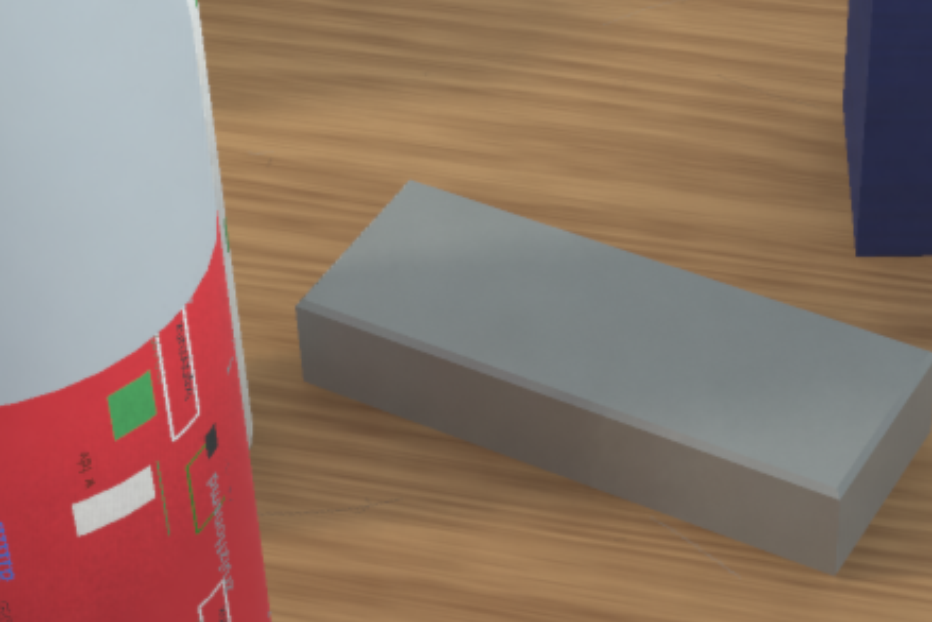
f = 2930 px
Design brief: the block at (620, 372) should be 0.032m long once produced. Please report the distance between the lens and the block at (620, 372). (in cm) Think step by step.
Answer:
Physical size ≈ 12.9 cm
Endpoints: (336, 263), (902, 471)
Apparent size = √((902 − 336)² + (471 − 263)²) = 603 px
Distance = focal length × physical size / apparent size = 2930 × 12.9 / 603 = 62.7 cm
